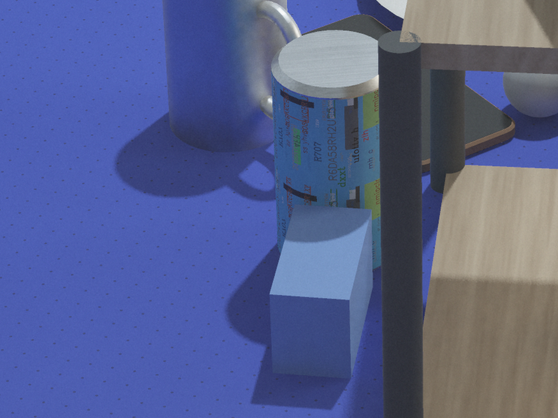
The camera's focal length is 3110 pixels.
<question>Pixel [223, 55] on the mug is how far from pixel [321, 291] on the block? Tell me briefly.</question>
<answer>0.22 m or so.</answer>
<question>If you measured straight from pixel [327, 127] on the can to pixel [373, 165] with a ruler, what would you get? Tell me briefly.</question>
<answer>About 0.04 m, straight-line.</answer>
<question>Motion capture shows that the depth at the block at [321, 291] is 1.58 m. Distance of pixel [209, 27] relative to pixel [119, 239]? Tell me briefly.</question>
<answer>0.13 m</answer>
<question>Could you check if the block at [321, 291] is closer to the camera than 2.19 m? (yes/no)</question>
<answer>Yes.</answer>
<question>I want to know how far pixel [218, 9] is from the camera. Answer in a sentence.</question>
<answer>It's 1.73 m away.</answer>
